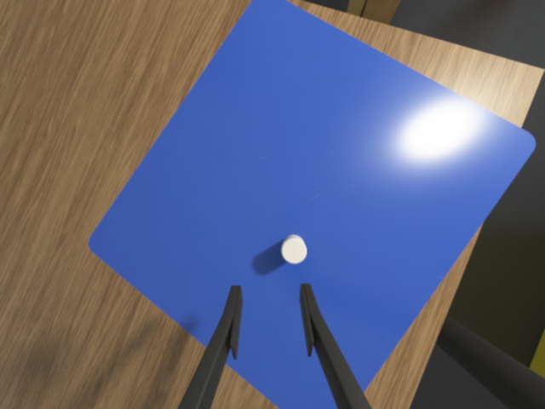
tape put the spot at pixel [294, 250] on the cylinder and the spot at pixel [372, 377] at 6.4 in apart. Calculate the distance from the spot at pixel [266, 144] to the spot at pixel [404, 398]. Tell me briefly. Straight line: 12 in.
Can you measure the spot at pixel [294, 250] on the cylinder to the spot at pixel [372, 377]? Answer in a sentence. It's 6.4 in, as stated.
